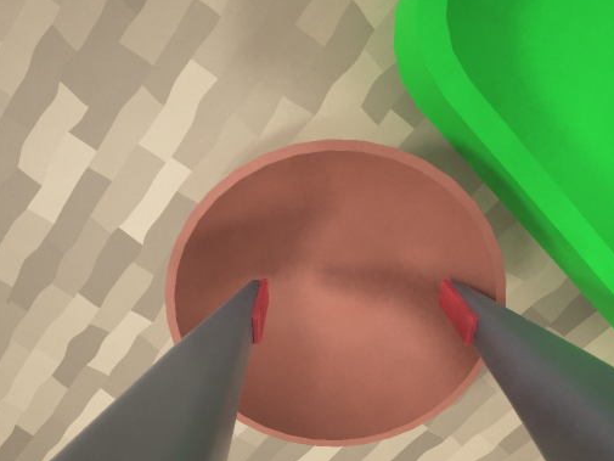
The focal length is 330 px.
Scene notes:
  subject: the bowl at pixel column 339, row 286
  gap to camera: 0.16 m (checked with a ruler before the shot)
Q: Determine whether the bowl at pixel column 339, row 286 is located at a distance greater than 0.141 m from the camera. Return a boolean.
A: true
